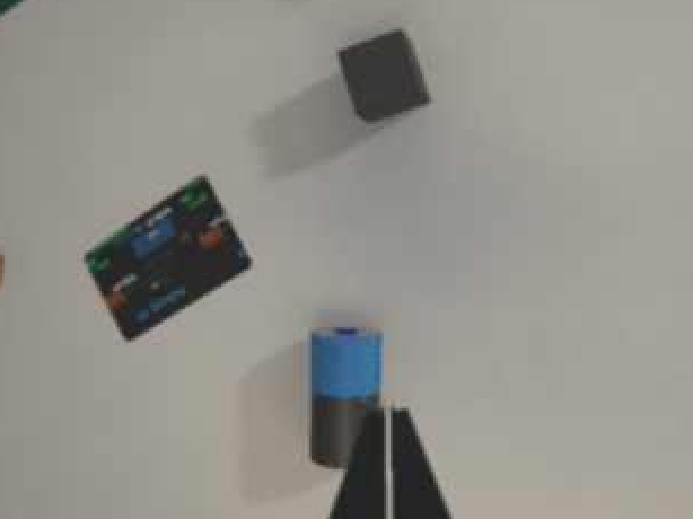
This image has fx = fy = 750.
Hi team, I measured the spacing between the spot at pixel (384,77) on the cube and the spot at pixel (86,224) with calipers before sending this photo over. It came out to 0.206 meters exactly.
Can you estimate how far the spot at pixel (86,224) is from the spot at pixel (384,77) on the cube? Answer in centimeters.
20.6
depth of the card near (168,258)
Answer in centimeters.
42.4
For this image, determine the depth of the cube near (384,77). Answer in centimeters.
35.4
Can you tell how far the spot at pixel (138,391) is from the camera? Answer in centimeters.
43.6
